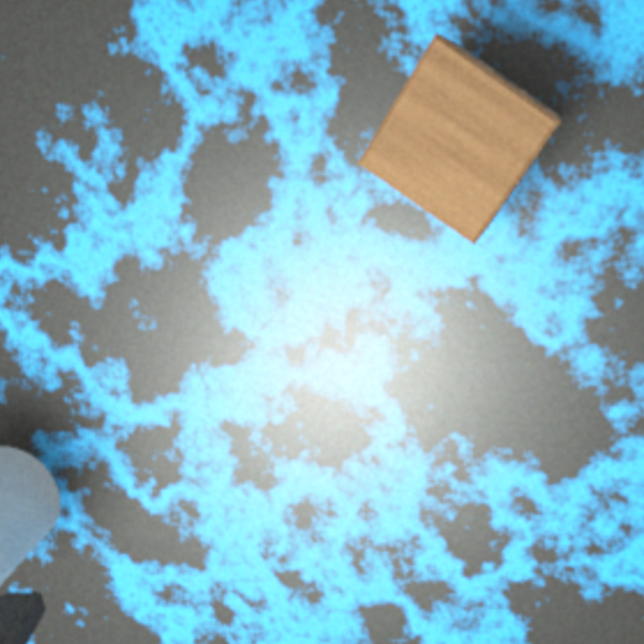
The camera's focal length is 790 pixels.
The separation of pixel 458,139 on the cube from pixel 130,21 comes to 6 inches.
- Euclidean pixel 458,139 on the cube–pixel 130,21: 6 inches.
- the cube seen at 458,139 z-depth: 10 inches.
